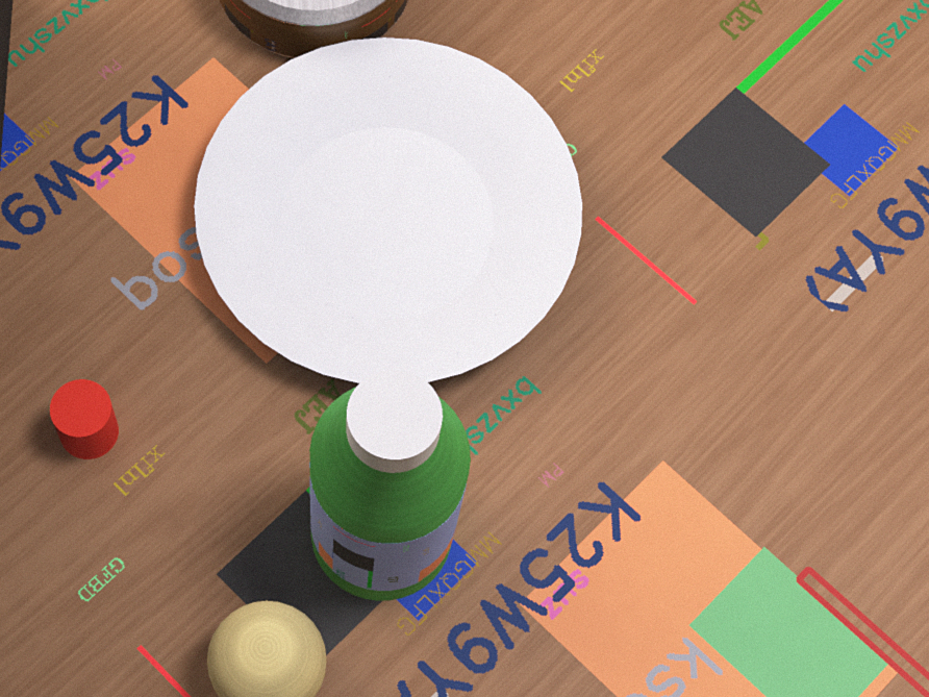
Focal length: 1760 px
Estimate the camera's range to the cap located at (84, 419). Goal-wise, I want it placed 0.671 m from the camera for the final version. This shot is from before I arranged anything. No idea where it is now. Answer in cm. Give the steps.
Actual span ≈ 3.1 cm
Opposite edges: (71, 381), (97, 457)
Span in pixels = √((97 - 71)² + (457 - 381)²) = 80 px
Depth = focal length · actual span / span in pixels = 1760 · 3.1 / 80 = 68.2 cm
